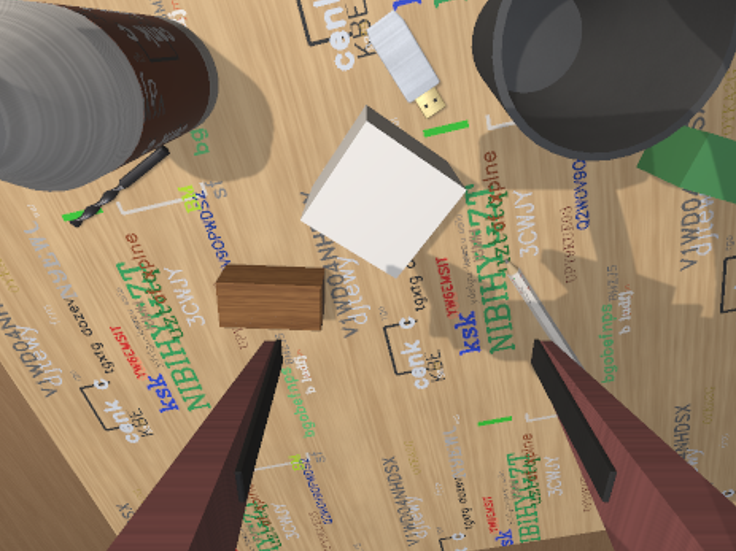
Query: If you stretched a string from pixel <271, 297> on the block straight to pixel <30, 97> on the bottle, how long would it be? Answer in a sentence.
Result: I'd say 15.9 cm.
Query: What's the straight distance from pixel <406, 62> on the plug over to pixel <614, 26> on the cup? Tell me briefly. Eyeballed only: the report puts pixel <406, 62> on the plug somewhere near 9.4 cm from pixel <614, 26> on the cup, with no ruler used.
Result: Roughly 9.3 cm in a straight line.
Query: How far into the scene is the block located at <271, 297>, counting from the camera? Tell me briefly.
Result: Somewhere near 26.1 cm.
